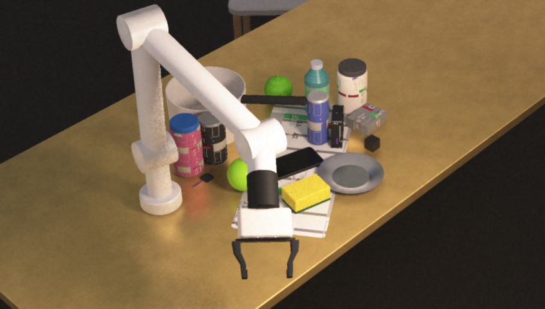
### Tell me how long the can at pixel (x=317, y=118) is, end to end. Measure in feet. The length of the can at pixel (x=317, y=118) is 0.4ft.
0.4ft.

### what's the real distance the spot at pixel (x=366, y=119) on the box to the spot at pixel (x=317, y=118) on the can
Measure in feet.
Roughly 0.4ft.

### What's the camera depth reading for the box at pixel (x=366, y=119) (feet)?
Roughly 7.4ft.

